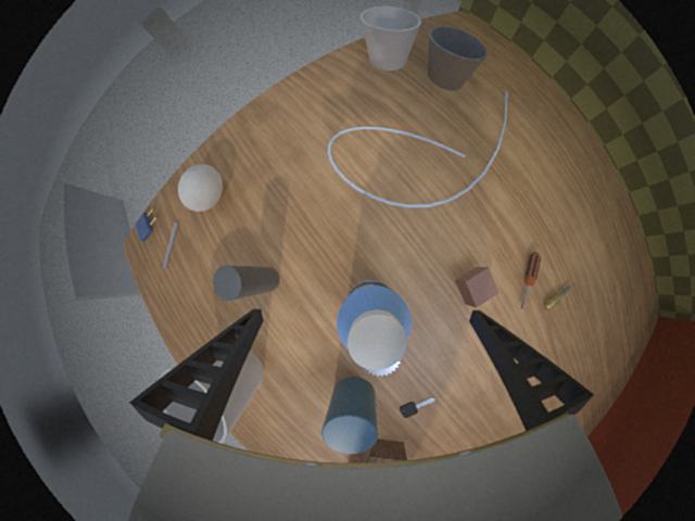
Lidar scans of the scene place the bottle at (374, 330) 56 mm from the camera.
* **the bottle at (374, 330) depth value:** 56 mm
